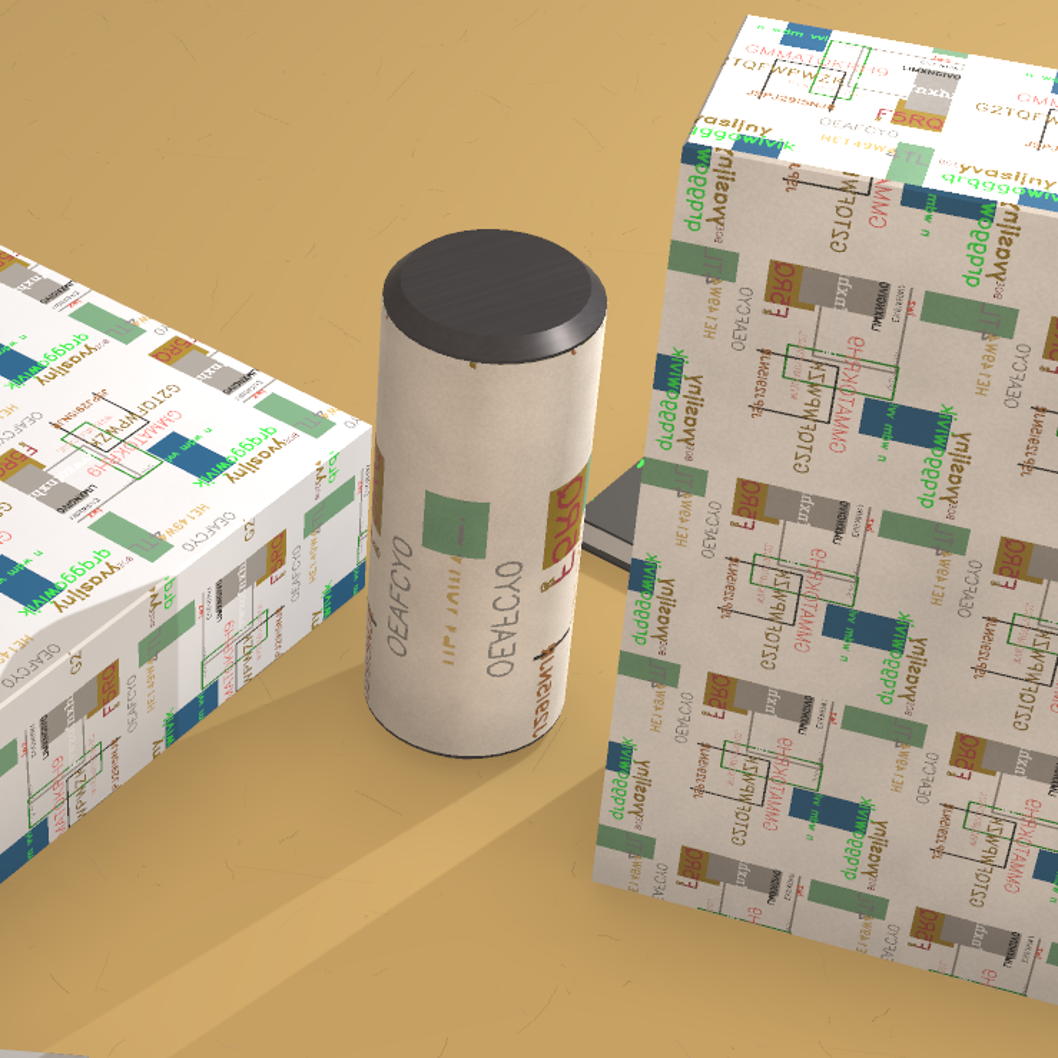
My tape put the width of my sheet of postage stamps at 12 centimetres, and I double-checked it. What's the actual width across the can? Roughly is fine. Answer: 5 centimetres.
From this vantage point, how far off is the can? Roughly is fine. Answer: 68 centimetres.
